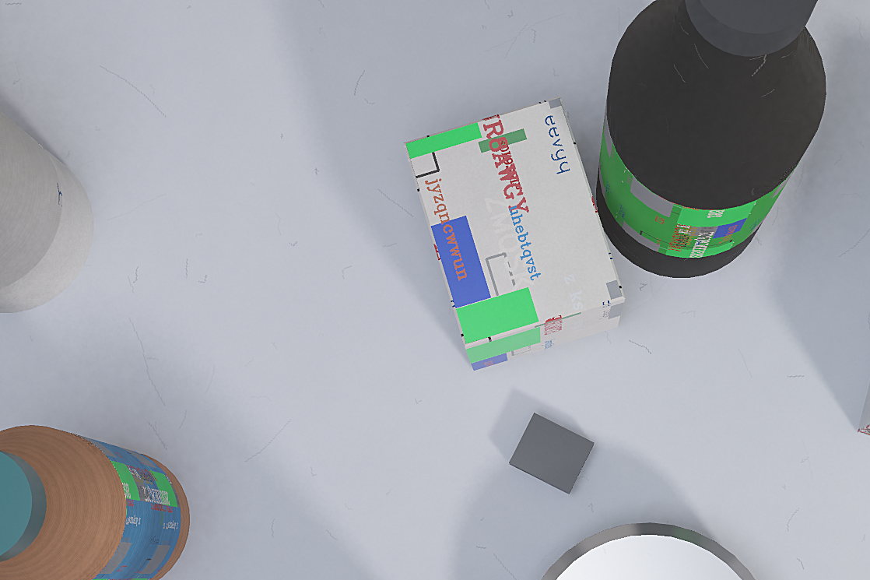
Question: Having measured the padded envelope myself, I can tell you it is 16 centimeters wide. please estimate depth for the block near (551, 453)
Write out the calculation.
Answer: True size ≈ 2.3 cm
Edge pixels: (521, 438), (581, 468)
Size in pixels = √((581 - 521)² + (468 - 438)²) = 67 px
Focal length ≈ 1710 px
Depth = focal length · true size / size in pixels = 1710 · 2.3 / 67 = 58.7 cm
